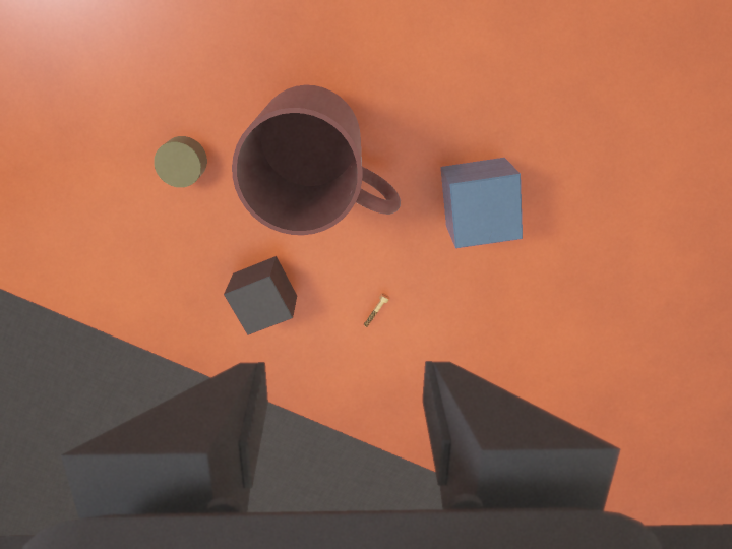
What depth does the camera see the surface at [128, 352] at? 137.1 centimeters
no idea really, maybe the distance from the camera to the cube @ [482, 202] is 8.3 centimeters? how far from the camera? 43 centimeters
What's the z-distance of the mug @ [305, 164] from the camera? 46.3 centimeters
